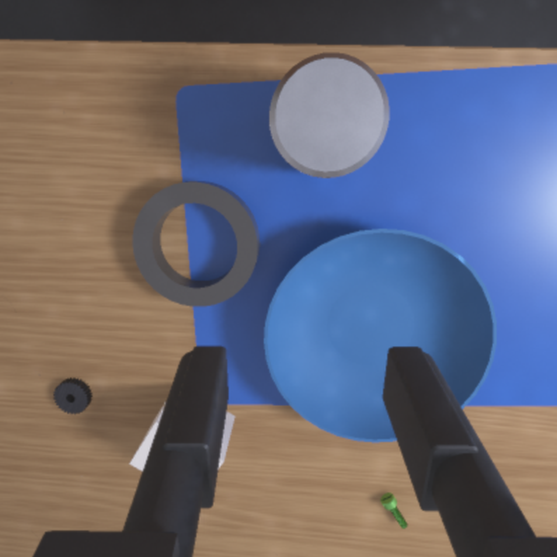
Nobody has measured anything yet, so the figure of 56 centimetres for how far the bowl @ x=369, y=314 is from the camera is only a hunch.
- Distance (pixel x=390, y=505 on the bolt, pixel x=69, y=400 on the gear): 34.5 centimetres
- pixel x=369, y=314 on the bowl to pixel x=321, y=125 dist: 19.9 centimetres
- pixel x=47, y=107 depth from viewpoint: 37.3 centimetres
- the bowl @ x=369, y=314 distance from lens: 40.5 centimetres
